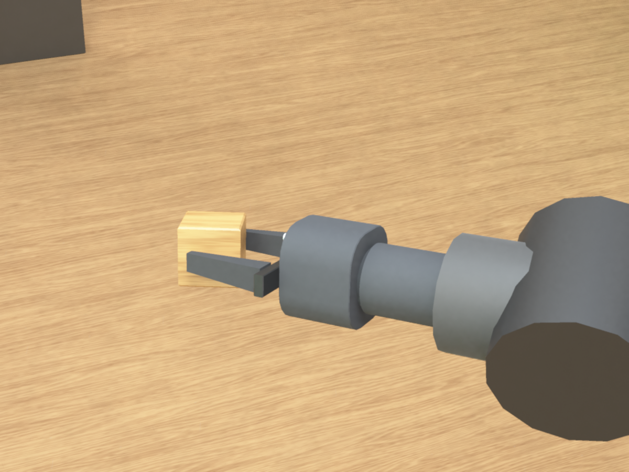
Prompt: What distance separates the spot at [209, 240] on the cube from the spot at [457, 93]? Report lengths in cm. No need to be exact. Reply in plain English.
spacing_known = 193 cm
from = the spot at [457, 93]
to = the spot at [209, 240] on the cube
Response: 193 cm

